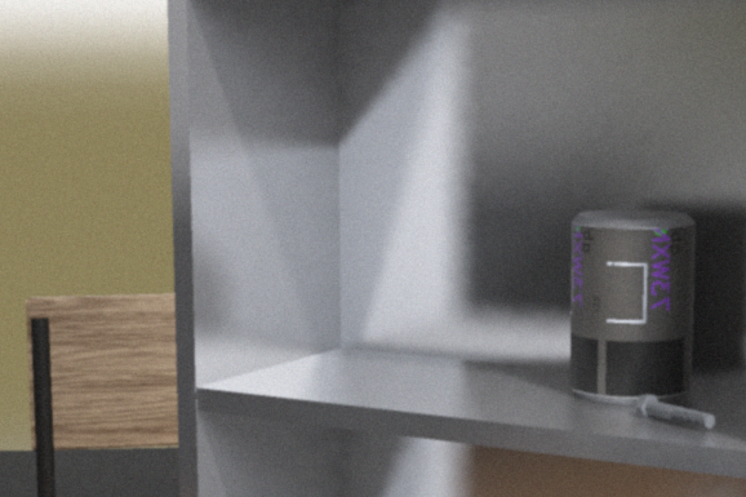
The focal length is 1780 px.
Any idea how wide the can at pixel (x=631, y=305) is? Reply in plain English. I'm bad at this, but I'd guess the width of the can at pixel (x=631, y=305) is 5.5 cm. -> 7.2 cm wide.
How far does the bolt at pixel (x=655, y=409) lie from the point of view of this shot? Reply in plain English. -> Looks like 101.6 cm.
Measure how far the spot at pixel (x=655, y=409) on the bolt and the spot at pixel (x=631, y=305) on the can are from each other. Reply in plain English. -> ~7 cm
